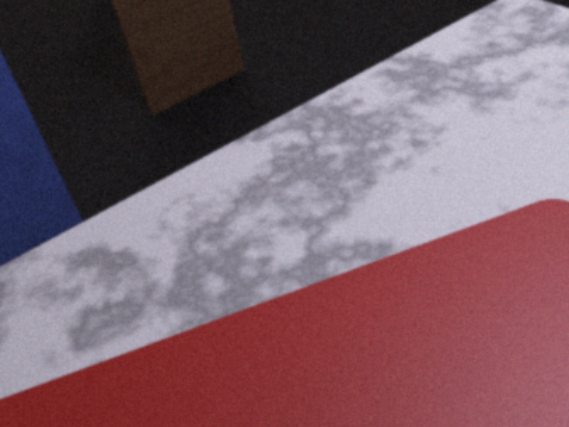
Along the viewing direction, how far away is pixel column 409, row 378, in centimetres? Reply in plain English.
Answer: Seen from the camera, pixel column 409, row 378 lies at a depth of 30.3 cm.
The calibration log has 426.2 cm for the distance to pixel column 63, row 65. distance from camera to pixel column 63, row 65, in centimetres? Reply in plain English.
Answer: The depth at pixel column 63, row 65 is 426.2 cm.
